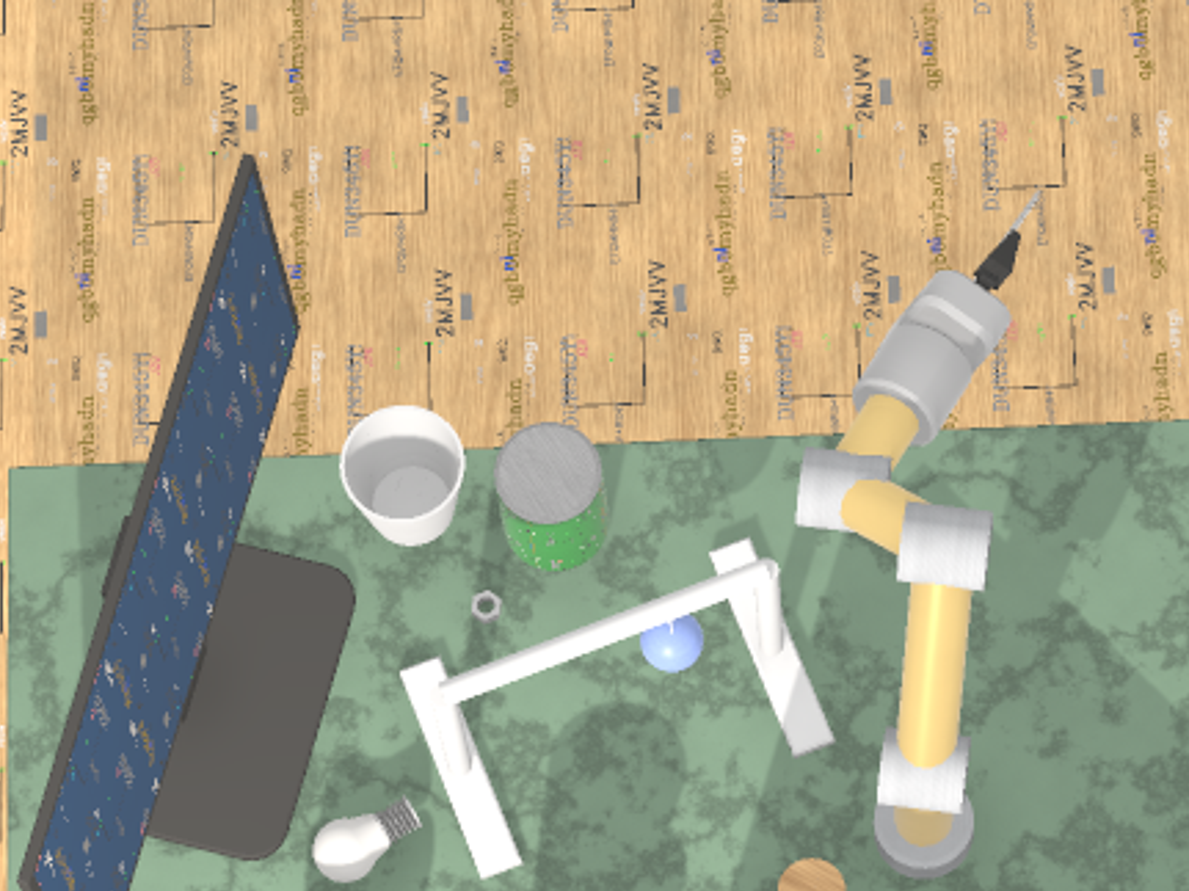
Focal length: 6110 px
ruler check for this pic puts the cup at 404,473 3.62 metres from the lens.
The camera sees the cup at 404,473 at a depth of 3.62 metres.
